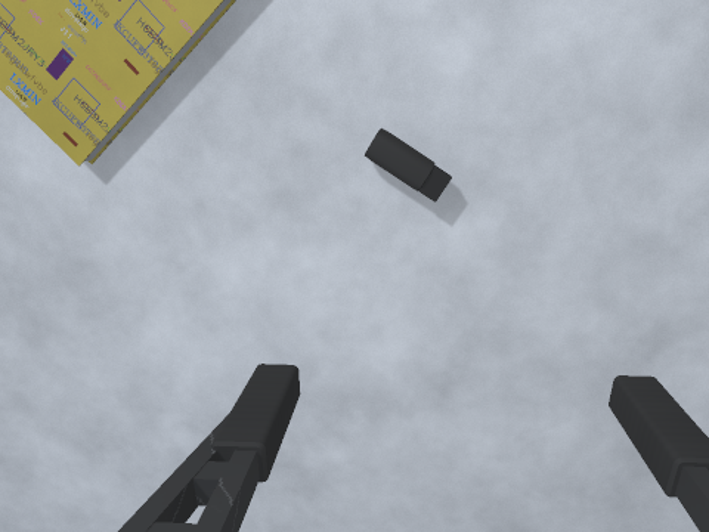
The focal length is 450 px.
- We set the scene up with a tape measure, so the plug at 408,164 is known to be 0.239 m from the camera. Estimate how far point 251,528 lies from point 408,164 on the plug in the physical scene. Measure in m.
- Approximately 0.301 m.
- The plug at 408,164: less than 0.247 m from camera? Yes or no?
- Yes.
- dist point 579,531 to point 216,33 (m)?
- Approximately 0.402 m.
